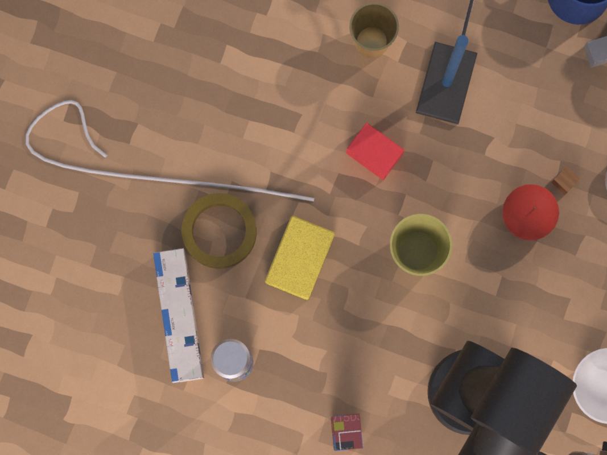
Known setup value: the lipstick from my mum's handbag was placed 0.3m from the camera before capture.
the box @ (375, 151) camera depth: 2.4m
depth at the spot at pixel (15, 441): 2.4m
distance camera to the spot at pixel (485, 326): 2.4m
